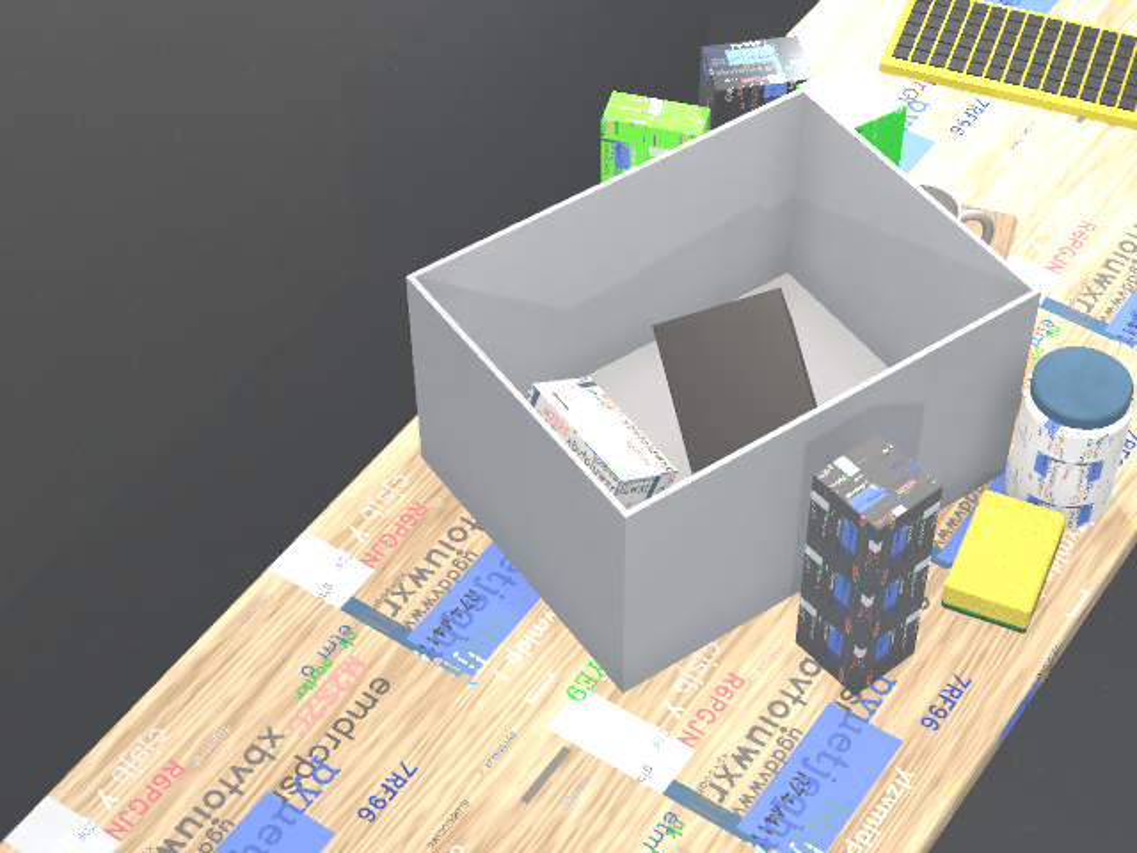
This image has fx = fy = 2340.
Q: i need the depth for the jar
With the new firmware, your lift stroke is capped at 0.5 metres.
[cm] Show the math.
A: Actual span ≈ 13.7 cm
Edges: (1051, 508), (1091, 348)
Span in pixels = √((1091 − 1051)² + (508 − 348)²) = 165 px
Depth = focal length × actual span ÷ span in pixels = 2340 × 13.7 ÷ 165 = 194.3 cm
